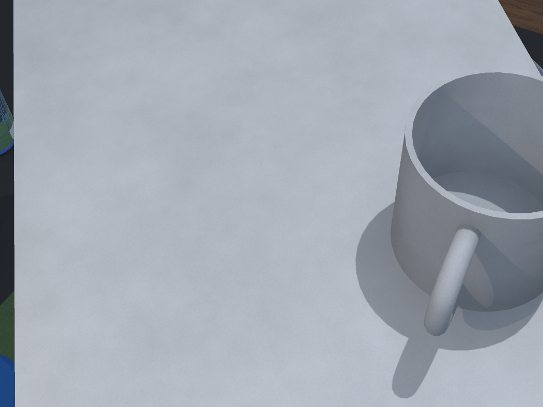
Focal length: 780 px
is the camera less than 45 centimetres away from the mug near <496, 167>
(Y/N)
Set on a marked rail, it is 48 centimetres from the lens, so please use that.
N

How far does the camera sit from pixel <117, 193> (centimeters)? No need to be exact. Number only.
50

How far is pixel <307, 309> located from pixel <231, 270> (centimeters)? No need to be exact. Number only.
5

